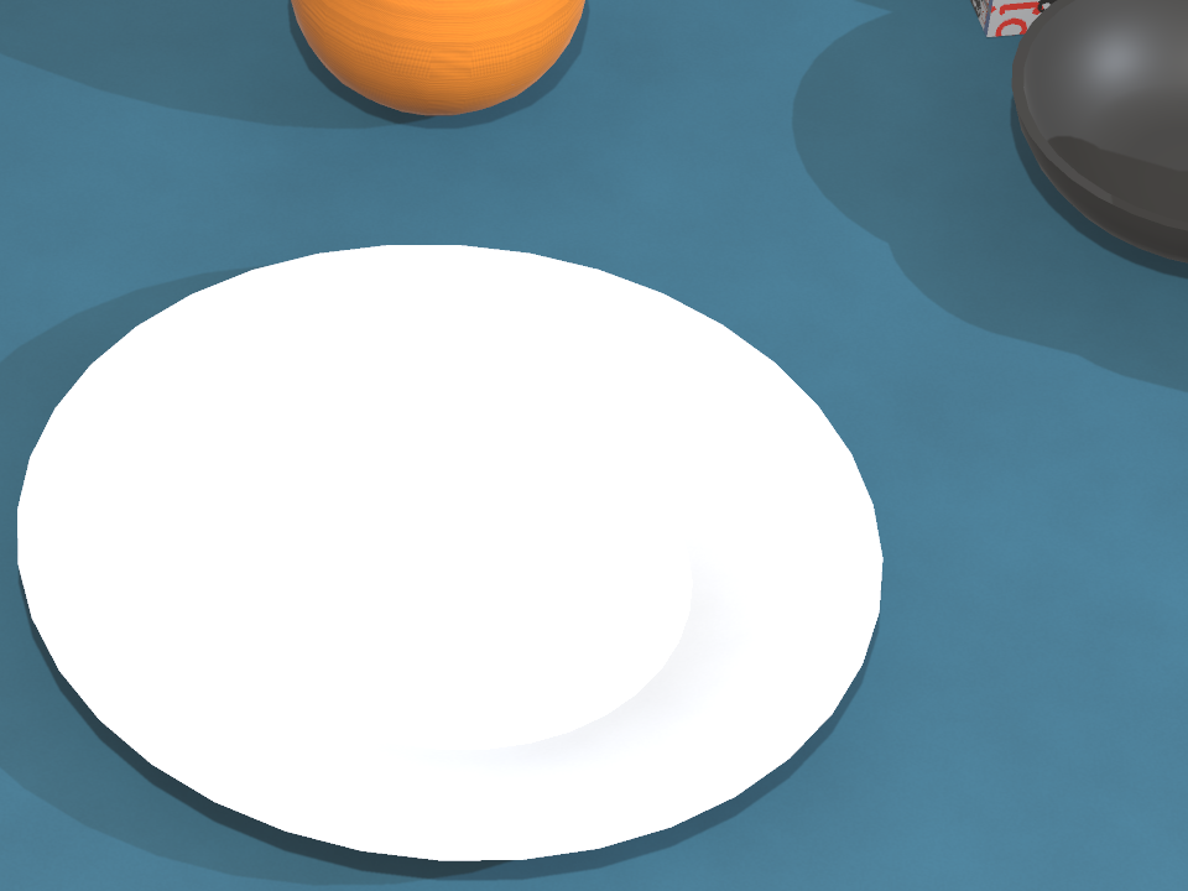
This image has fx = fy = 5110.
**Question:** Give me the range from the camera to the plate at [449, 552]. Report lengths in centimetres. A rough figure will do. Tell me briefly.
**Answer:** 118cm, roughly.

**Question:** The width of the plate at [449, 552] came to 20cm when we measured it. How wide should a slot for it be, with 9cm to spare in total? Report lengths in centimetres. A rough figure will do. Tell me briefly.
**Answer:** It works out to 29cm.

